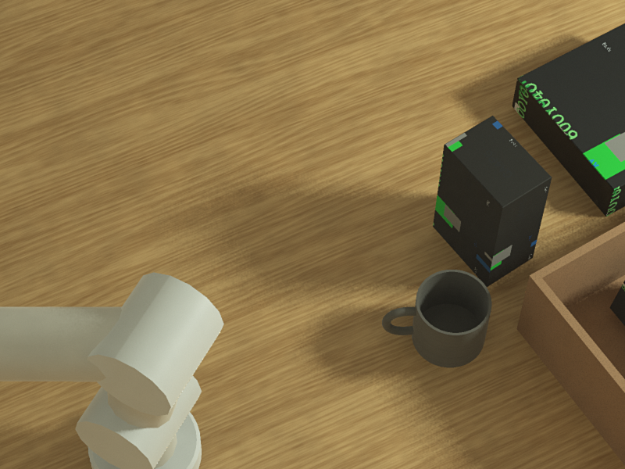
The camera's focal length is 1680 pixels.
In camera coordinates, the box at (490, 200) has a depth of 6 feet.
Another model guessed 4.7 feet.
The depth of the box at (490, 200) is 6 feet.
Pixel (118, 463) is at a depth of 5.8 feet.
